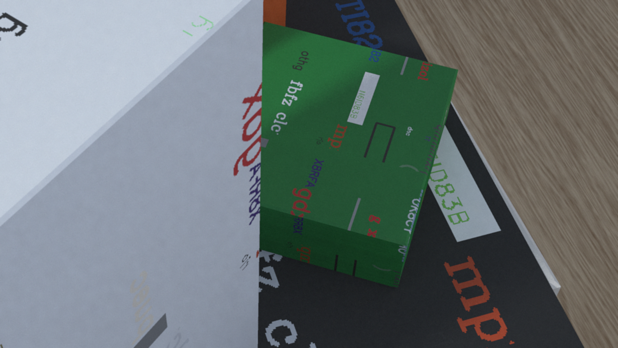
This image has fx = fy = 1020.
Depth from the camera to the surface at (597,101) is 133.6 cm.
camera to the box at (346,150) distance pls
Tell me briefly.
30.9 cm.
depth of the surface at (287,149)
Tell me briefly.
30.8 cm from the camera.
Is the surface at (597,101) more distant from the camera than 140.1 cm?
nope
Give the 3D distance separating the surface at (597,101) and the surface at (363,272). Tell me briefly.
Straight line: 109.8 cm.
